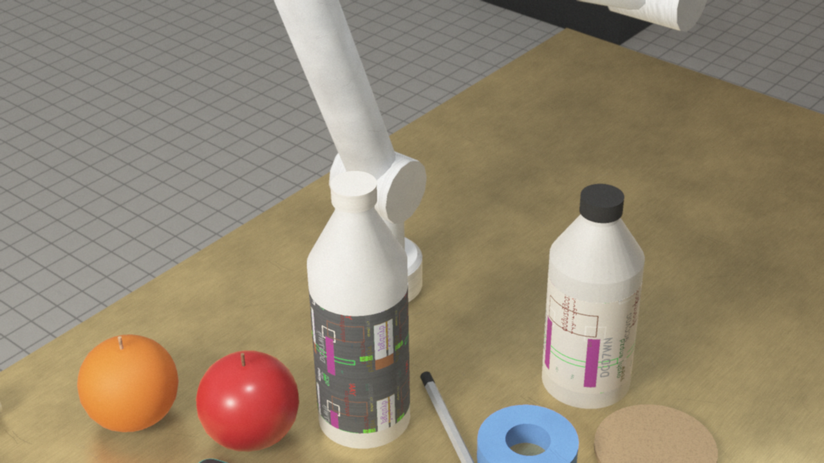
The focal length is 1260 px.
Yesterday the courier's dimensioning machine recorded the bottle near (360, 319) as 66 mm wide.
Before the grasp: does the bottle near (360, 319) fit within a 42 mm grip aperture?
nope
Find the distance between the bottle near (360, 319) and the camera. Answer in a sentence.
The camera is 831 mm from the bottle near (360, 319).
